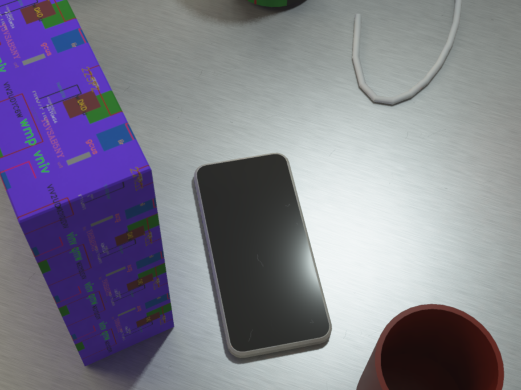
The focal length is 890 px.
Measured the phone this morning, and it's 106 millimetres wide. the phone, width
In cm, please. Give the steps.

True span ≈ 10.6 cm (from the question)
So the width is 10.6 cm.
